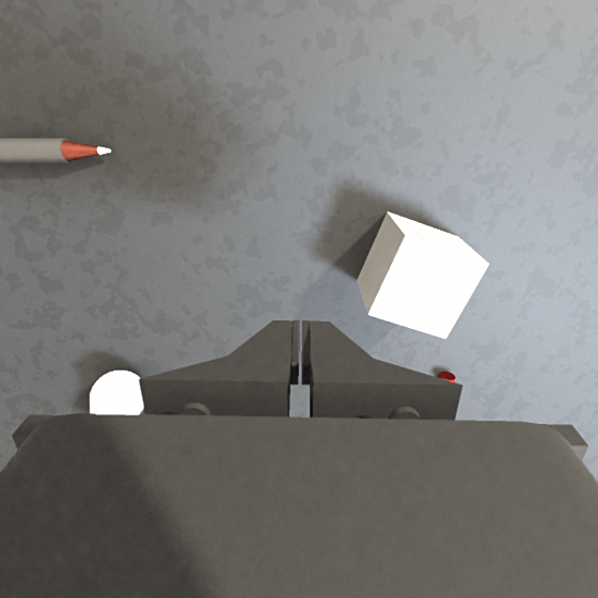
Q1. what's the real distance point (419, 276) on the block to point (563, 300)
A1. 0.083 m

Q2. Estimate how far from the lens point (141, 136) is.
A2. 0.151 m

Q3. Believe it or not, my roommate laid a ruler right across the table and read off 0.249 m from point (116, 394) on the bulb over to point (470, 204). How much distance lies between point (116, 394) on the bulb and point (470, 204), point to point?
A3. 0.249 m

